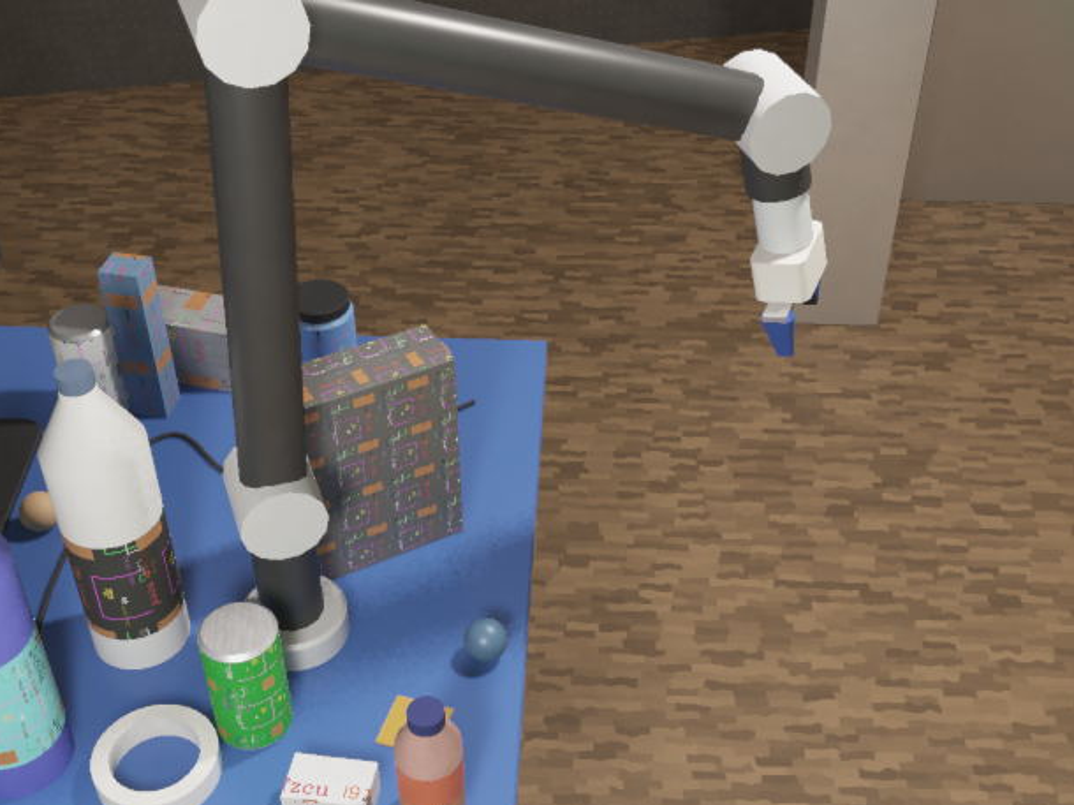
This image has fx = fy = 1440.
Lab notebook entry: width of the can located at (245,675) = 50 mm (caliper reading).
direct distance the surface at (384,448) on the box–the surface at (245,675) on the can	205 mm
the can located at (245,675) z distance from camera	945 mm
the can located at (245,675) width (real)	50 mm
